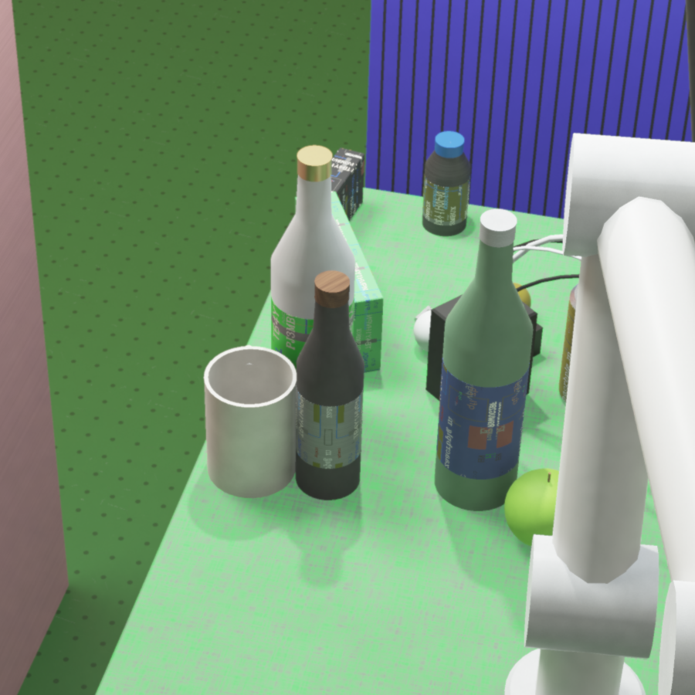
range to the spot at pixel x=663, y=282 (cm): 135
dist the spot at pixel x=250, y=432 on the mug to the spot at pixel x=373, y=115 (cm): 83
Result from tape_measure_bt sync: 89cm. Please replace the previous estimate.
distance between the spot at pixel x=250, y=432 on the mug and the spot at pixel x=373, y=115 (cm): 89
